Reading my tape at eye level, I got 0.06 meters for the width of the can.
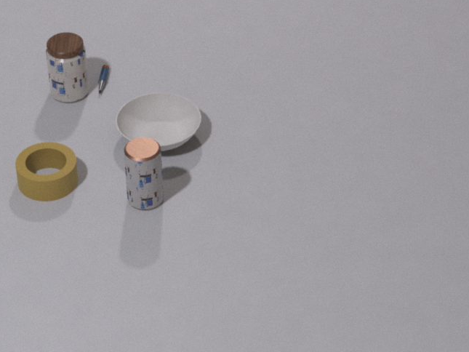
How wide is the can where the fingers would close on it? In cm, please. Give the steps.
Physical span ≈ 6.0 cm (given)
There's nothing to calculate: the width is 6.0 cm.
